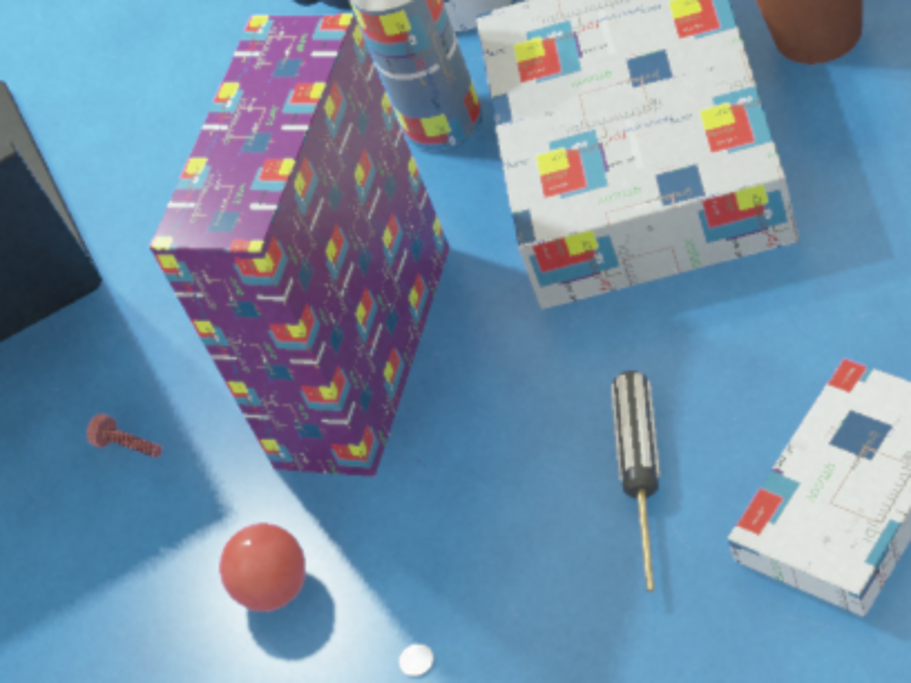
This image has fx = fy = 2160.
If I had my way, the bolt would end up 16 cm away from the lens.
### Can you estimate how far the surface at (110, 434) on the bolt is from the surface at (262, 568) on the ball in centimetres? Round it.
18 cm

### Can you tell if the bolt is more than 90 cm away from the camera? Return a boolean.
true

